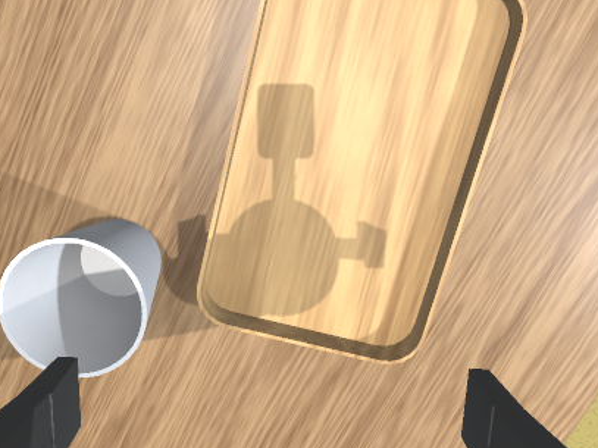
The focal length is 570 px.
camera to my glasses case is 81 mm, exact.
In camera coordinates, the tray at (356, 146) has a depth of 415 mm.
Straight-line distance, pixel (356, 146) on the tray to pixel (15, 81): 249 mm.
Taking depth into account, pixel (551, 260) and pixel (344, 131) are 187 mm apart.
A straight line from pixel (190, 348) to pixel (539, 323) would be 276 mm long.
